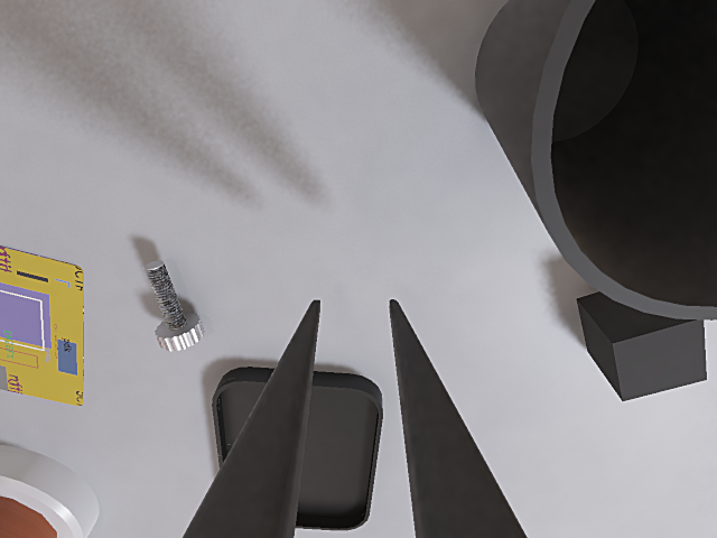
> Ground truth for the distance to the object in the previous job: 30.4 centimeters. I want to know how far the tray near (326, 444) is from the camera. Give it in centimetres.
About 23 centimeters.
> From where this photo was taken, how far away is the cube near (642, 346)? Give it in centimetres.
About 16 centimeters.
